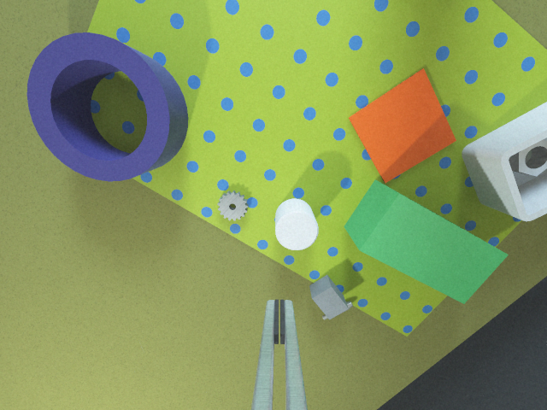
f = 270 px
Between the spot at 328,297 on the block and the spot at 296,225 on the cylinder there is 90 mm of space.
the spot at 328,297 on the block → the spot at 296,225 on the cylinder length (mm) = 90
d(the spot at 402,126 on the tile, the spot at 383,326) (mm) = 212
